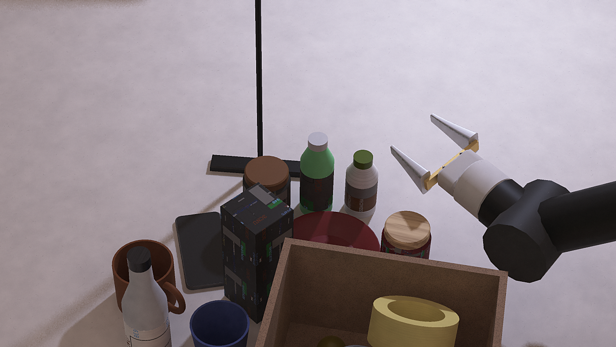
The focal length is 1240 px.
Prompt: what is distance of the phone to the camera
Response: 1.86 m

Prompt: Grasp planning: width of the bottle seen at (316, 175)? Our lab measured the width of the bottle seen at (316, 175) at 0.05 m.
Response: 0.05 m

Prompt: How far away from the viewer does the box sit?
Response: 1.64 m

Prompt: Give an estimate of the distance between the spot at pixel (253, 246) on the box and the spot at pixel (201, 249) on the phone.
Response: 0.22 m

